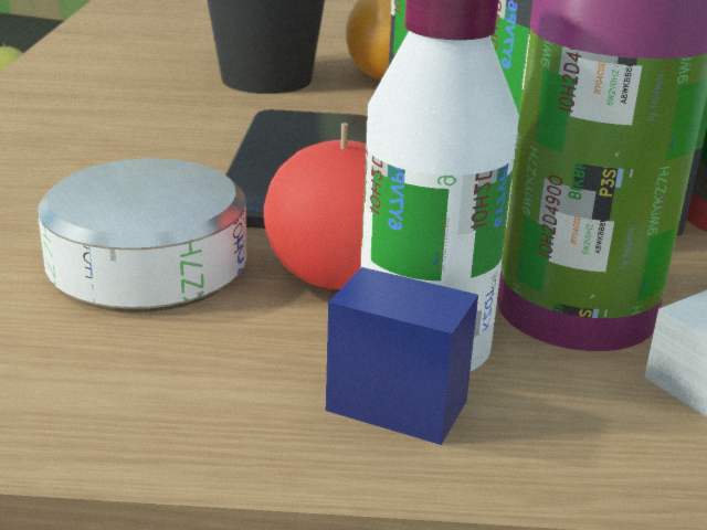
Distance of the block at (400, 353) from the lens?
0.312 meters.
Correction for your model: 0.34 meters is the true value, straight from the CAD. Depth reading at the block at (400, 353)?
0.34 meters.
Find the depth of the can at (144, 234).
0.406 meters.
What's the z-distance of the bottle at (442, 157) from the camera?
0.342 meters.
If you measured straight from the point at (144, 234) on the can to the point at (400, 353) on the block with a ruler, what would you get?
0.131 meters.
